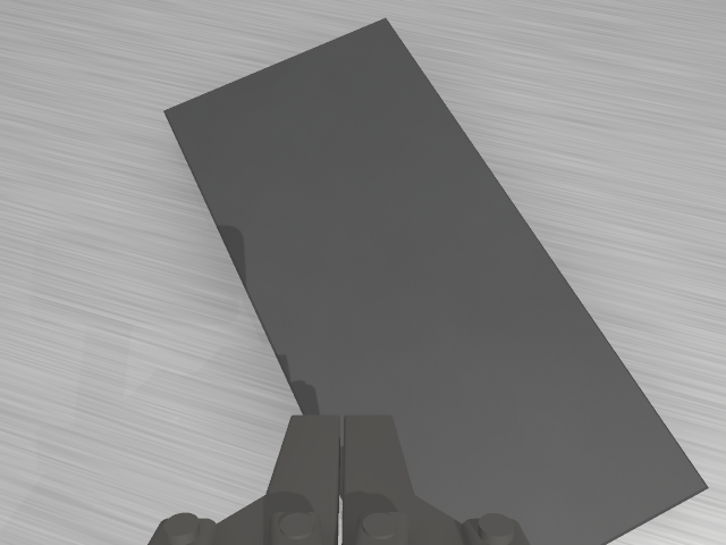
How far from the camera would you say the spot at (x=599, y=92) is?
29.3 cm
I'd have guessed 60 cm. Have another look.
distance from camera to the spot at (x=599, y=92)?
29.3 cm
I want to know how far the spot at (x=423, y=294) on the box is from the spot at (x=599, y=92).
12.8 cm
